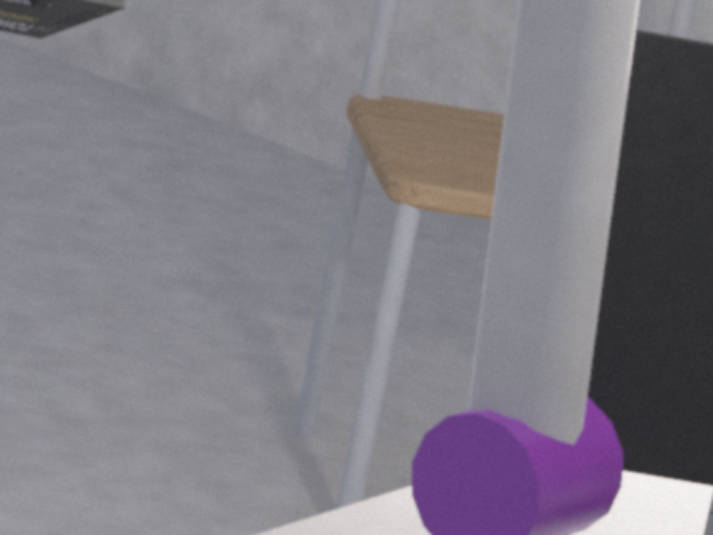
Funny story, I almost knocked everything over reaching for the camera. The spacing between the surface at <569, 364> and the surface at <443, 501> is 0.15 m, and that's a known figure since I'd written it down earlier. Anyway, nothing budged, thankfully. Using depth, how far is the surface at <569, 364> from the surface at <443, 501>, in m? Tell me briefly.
Based on your figure, 0.15 m.
